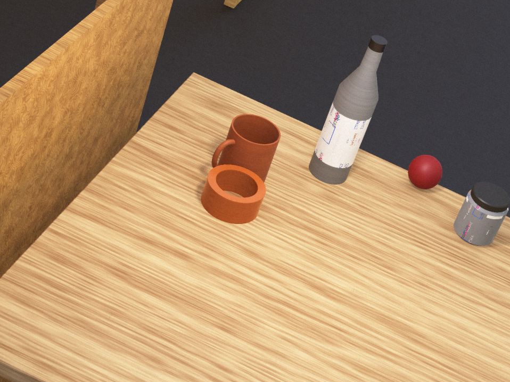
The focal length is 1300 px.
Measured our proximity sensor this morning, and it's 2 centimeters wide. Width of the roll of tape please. 10 centimeters
